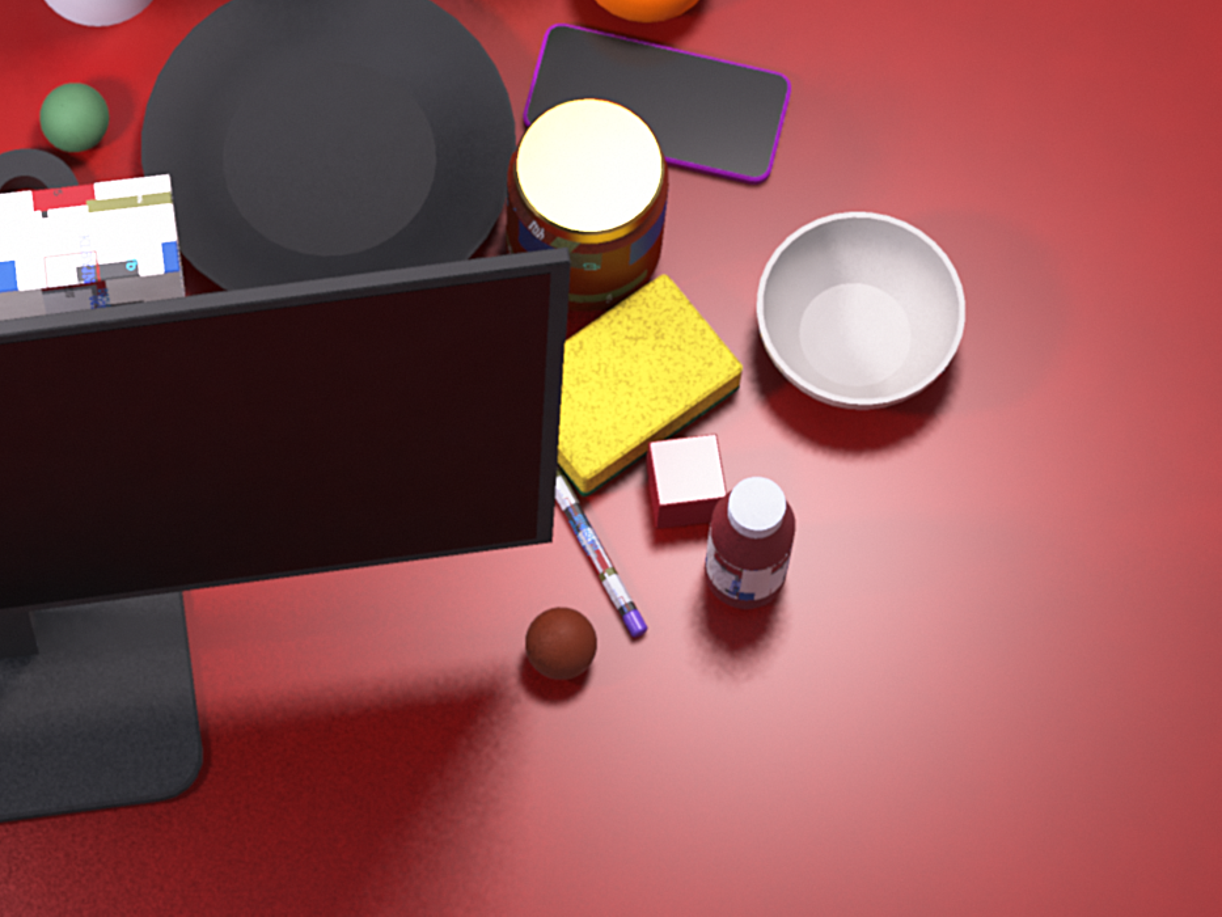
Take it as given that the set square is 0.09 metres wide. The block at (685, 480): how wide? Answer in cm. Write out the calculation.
Distance from the camera ≈ 261.8 cm
Edge pixels: (650, 485), (724, 476)
Span in pixels = √((724 − 650)² + (485 − 476)²) = 75 px
Focal length ≈ 4750 px
Actual span = distance from the camera × span in pixels / focal length = 261.8 × 75 / 4750 = 4.1 cm
